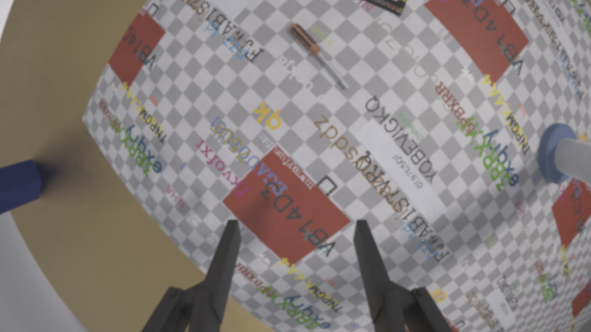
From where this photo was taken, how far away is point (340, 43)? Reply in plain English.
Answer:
It's roughly 0.257 meters from the lens.
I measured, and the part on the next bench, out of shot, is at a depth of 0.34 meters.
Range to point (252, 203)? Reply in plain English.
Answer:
0.319 meters.
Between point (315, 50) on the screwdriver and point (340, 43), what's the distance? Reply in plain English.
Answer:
About 0.033 meters apart.
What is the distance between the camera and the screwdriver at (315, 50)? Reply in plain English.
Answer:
Somewhere near 0.252 meters.
